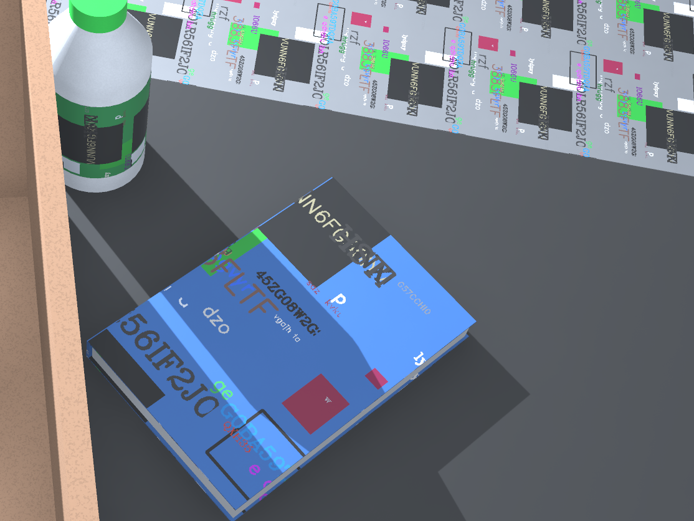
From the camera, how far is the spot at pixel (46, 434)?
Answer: 29.3 inches.
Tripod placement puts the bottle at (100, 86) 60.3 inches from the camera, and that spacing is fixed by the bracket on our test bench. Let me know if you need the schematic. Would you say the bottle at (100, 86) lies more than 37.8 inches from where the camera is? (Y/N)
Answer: Y.
